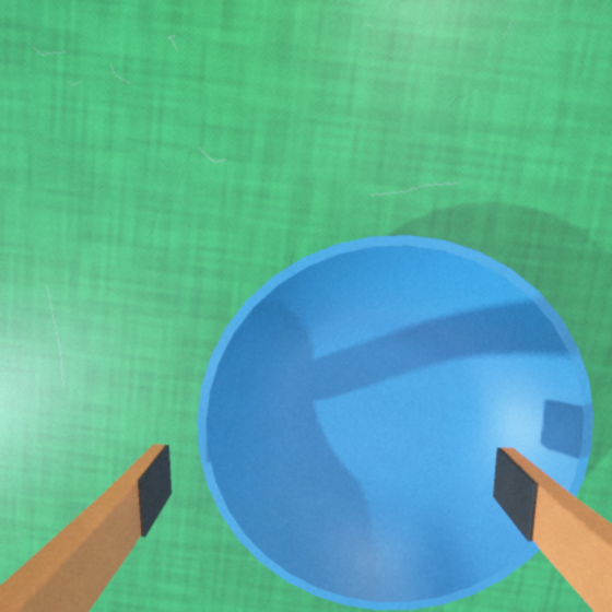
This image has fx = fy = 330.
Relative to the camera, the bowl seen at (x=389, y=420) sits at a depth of 0.131 metres.
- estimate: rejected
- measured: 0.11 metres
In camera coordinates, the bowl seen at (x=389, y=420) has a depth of 0.11 metres.
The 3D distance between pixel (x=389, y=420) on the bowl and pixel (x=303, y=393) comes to 0.03 metres.
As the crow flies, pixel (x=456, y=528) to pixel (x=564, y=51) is 0.15 metres.
